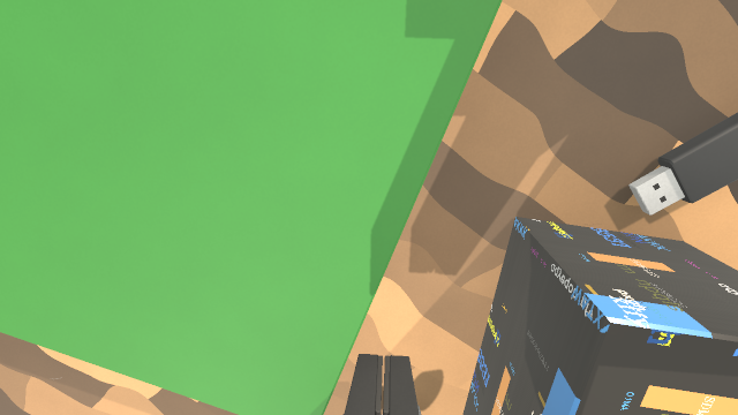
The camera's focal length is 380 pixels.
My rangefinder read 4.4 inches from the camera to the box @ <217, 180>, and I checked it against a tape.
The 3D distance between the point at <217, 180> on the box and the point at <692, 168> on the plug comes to 5.9 inches.
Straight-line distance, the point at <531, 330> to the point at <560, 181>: 2.1 inches.
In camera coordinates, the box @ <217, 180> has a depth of 4.4 inches.
